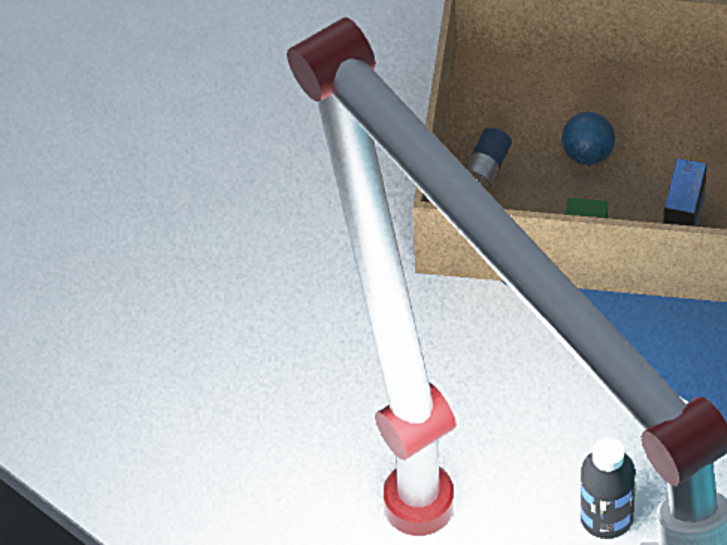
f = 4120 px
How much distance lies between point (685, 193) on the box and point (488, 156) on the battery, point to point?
0.22 metres
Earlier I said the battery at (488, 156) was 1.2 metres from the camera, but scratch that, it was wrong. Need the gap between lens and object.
4.32 metres
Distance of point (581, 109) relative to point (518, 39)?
0.1 metres
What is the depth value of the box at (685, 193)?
4.24 metres
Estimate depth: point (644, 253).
4.19 metres
